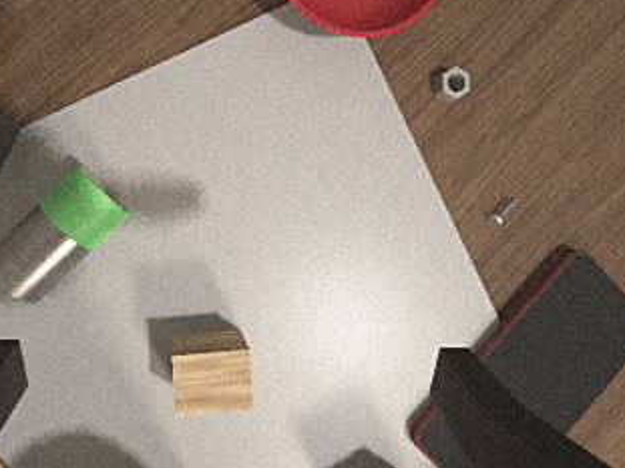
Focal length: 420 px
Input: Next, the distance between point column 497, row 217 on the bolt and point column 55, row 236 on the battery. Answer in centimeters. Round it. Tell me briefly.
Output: Around 24 cm.
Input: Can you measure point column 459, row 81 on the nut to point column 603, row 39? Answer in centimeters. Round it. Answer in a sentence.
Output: My estimate is 10 cm.
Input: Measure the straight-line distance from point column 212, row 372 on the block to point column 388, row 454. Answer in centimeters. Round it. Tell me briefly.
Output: approx 13 cm
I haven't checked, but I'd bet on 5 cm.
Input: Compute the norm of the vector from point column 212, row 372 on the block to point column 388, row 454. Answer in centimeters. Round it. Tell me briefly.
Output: ~13 cm
